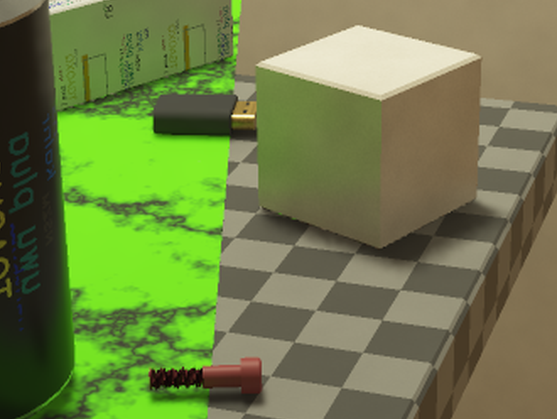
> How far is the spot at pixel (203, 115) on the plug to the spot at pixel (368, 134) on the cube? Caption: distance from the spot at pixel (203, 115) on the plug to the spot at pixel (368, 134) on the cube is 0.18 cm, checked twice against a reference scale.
It looks closer to 11.2 cm, so I'd double-check that 0.18 cm.
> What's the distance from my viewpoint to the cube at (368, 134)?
~48.9 cm.
